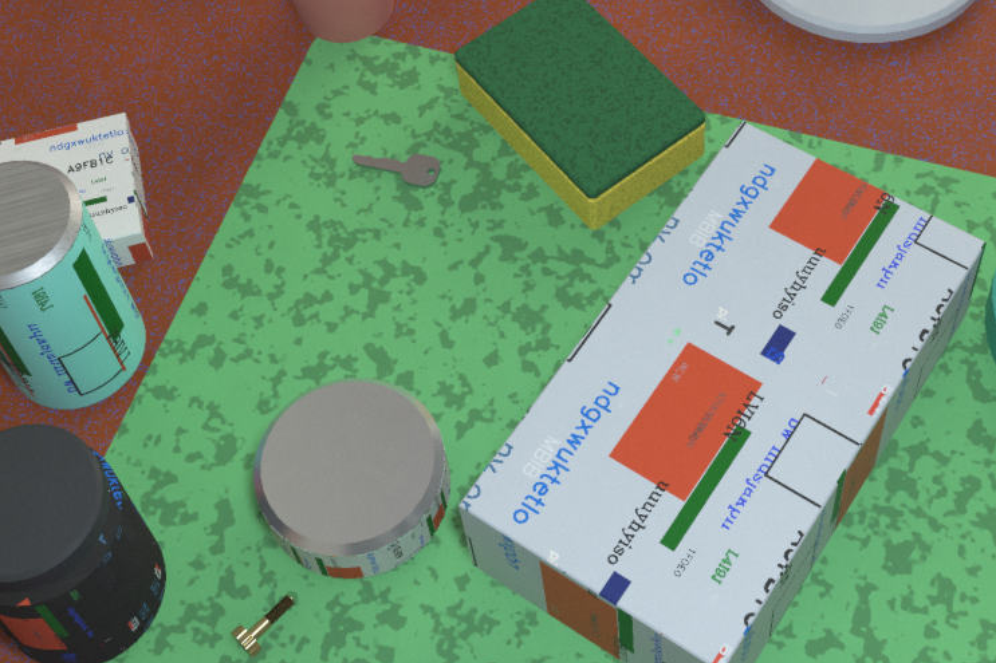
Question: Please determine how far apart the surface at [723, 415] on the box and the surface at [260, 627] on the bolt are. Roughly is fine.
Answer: 9 inches

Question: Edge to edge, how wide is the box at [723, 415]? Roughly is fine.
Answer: 5 inches

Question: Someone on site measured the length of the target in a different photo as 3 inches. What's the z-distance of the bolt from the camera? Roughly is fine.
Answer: 30 inches

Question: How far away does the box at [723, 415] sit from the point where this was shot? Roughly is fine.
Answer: 29 inches

